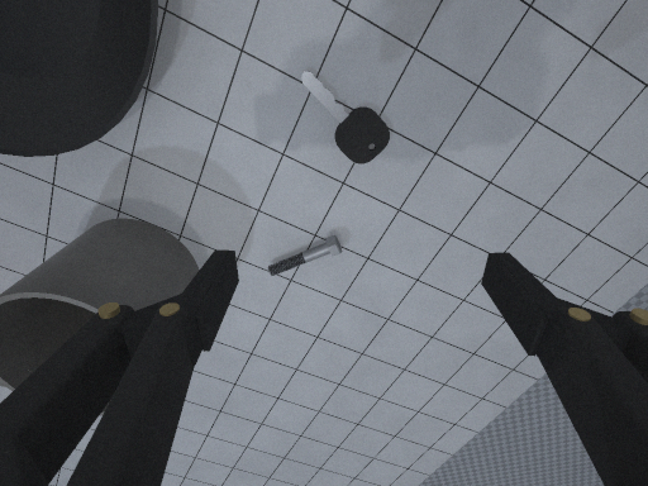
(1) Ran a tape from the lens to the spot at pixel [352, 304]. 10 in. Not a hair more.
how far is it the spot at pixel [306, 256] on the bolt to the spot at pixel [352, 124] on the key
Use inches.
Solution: ~3.3 in
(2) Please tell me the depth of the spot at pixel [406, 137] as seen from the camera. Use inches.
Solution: ~7.8 in
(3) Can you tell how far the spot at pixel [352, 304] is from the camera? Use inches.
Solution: 10 in
